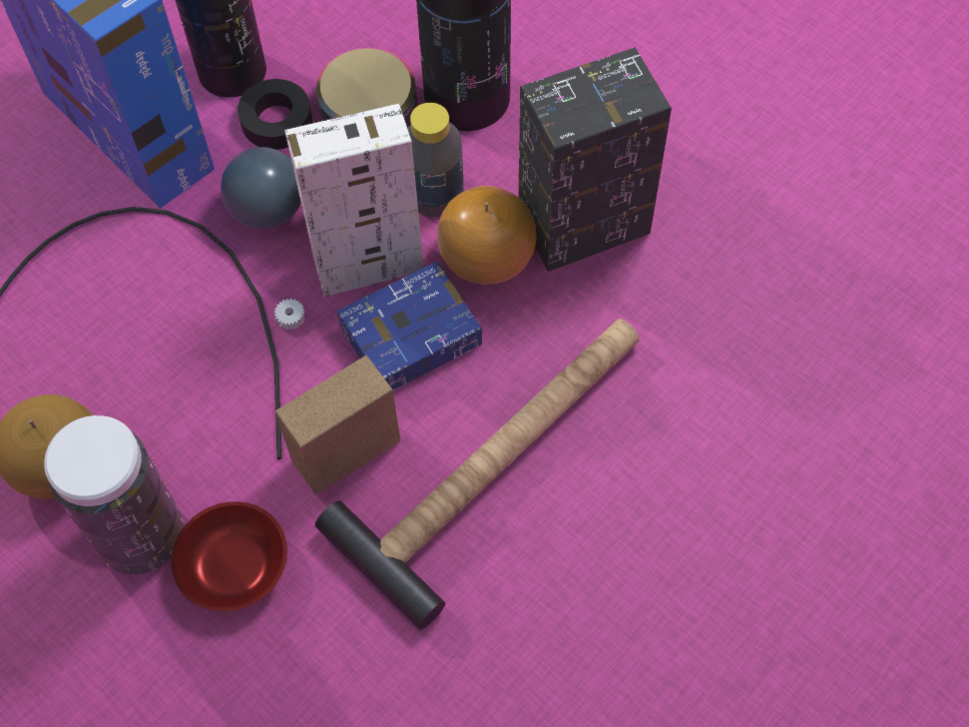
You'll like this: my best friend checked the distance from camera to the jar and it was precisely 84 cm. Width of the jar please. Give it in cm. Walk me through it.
Depth = 84.0 cm (from the question)
Edges: (75, 523), (154, 466)
Apparent size = √((154 - 75)² + (523 - 466)²) = 97 px
Focal length ≈ 1430 px
True size = depth × apparent size / focal length = 84.0 × 97 / 1430 = 5.7 cm
